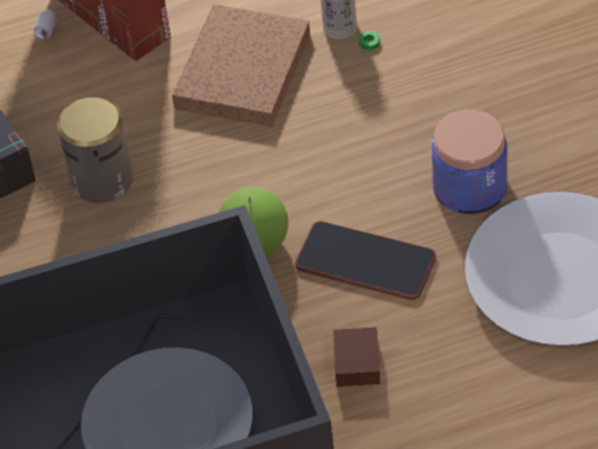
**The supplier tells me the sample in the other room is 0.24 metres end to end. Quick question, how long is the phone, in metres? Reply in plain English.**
Along its longest axis, the phone measures 0.15 metres.

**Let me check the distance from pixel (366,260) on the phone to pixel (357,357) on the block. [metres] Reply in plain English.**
Measured in 3D, the distance from pixel (366,260) on the phone to pixel (357,357) on the block is 0.15 metres.

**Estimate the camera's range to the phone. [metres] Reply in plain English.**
The distance between the lens and the phone is 2.55 metres.

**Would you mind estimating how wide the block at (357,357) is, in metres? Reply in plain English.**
The block at (357,357) measures 0.05 metres across.

